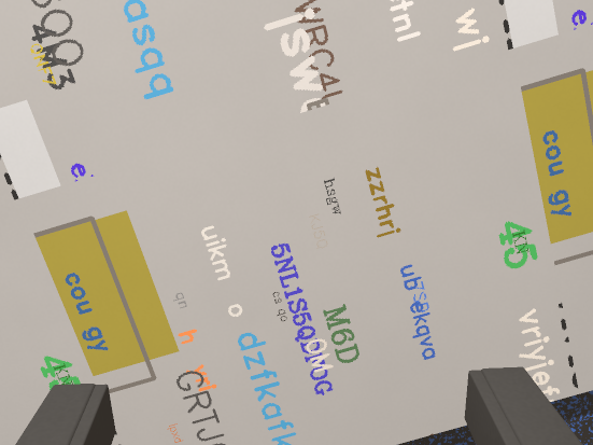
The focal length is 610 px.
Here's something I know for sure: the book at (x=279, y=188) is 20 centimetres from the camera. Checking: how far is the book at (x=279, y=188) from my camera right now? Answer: That's 20 centimetres.
